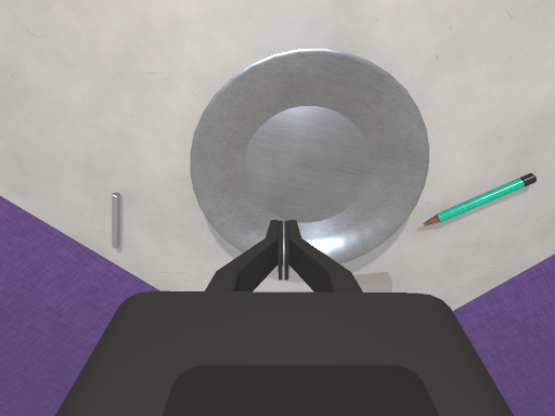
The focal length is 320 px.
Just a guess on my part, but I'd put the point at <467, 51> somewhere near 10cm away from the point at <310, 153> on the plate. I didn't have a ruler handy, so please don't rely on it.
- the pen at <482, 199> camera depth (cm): 26.9
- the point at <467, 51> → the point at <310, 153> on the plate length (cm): 12.7
